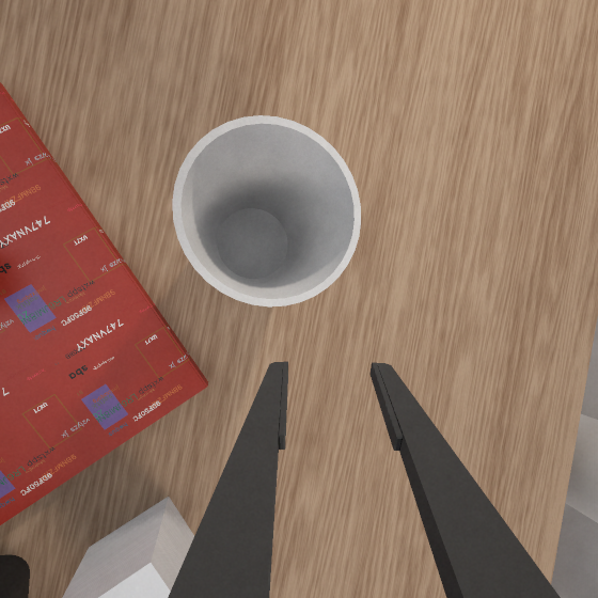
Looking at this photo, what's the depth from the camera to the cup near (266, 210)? 21cm
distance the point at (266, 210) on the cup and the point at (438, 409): 19.3cm
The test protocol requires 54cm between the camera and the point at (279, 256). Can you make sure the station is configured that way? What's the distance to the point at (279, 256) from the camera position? 21.4cm
